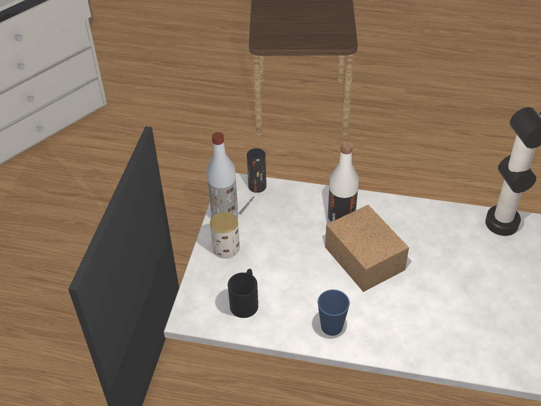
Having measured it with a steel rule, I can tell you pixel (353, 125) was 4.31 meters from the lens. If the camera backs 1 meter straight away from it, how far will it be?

That comes to 5.31 meters.

